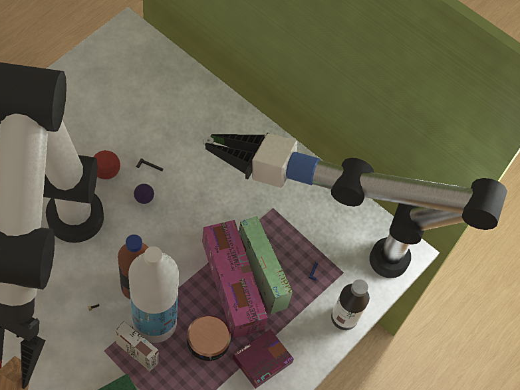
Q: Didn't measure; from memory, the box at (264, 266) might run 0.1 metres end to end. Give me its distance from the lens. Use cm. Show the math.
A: Actual size ≈ 19.4 cm
Endpoints: (244, 220), (284, 309)
Size in pixels = sqrt((284 - 244)^2 + (309 - 220)^2) = 98 px
Focal length ≈ 880 px
Distance = focal length * actual size / size in pixels = 880 * 19.4 / 98 = 174.2 cm
